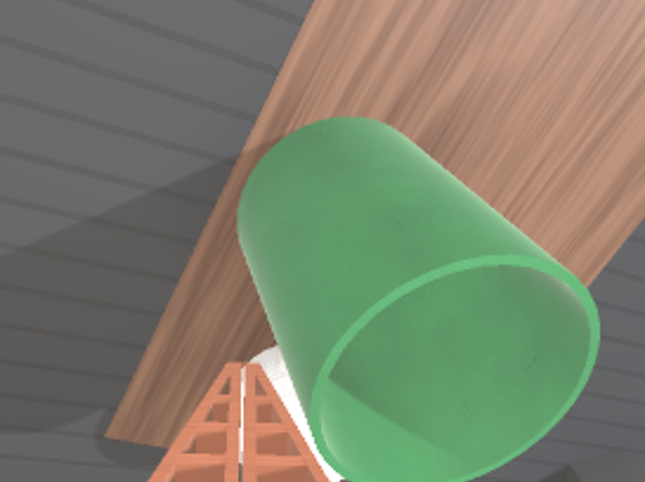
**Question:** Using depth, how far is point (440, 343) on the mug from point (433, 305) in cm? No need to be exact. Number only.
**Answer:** 2

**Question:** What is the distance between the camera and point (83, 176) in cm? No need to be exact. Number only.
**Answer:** 23

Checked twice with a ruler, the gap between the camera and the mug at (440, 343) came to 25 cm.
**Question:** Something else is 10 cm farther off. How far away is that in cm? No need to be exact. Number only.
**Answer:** 35

